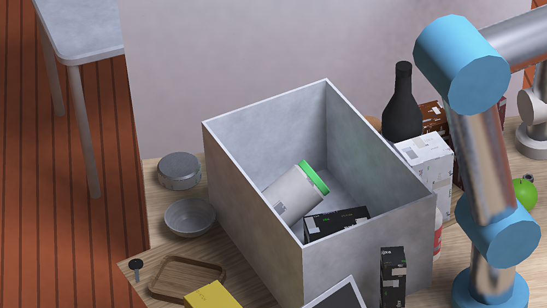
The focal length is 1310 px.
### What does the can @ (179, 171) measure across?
~0.08 m

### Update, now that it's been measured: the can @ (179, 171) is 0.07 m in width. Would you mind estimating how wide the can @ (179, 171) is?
0.07 m

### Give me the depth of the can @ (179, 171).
~2.17 m

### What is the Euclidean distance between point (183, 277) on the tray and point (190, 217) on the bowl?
~0.14 m

